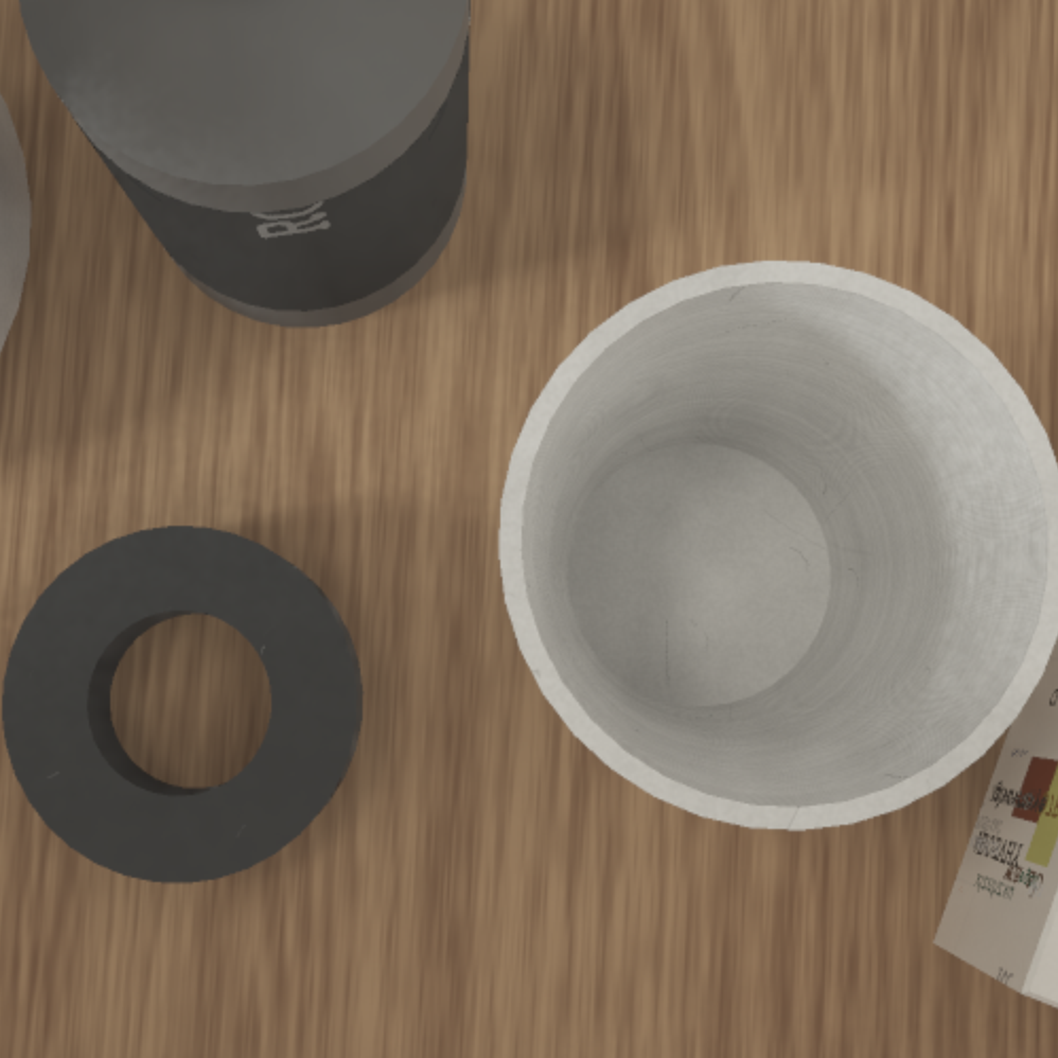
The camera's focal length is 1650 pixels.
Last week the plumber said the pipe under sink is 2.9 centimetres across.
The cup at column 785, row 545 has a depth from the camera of 30.2 centimetres.
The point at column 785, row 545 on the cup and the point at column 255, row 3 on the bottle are 15 centimetres apart.
